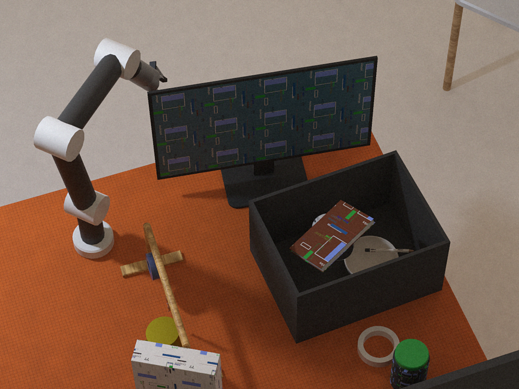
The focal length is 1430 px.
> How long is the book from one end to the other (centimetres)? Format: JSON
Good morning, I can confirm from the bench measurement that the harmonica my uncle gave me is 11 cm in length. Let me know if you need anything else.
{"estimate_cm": 18}
